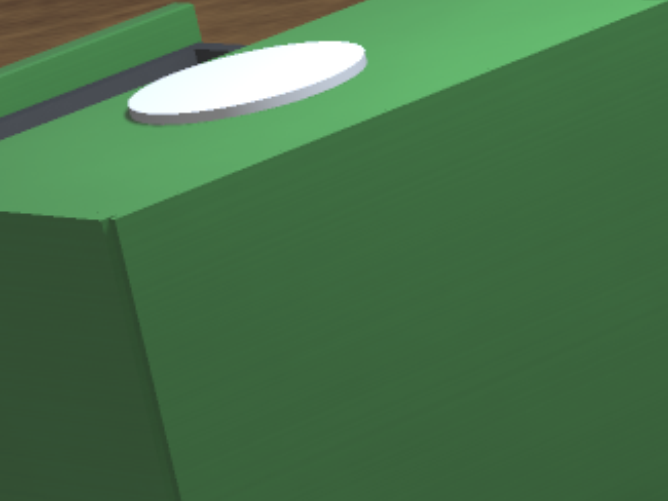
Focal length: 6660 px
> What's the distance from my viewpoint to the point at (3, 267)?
2.3 m.
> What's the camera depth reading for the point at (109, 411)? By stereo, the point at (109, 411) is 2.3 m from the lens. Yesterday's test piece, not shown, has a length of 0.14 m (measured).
2.3 m.
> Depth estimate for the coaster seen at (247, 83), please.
2.4 m.
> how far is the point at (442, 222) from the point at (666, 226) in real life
0.1 m.
